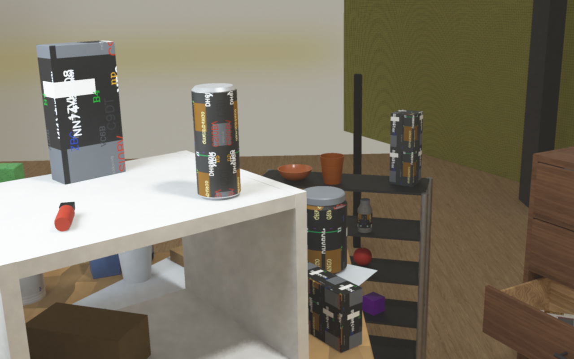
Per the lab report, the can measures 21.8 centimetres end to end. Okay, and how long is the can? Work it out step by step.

Actual size = 21.8 cm, as given
Answer: 21.8 cm
